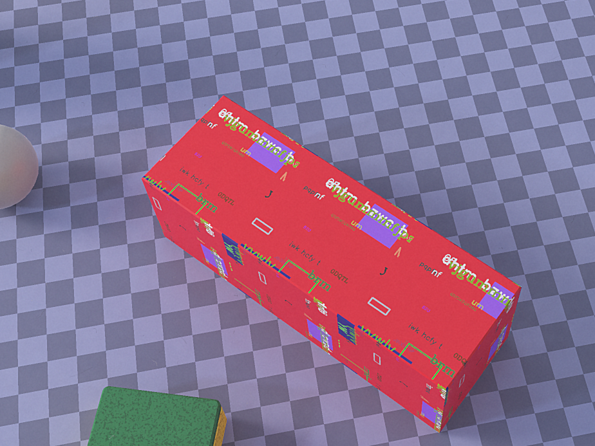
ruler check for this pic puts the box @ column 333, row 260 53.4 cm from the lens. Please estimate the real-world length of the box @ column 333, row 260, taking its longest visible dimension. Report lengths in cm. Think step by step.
Distance from the camera = 53.4 cm (as stated)
Endpoints: (176, 143), (487, 365)
Span in pixels = √((487 - 176)² + (365 - 143)²) = 382 px
Focal length ≈ 1030 px
Real span = distance from the camera · span in pixels / focal length = 53.4 · 382 / 1030 = 19.8 cm
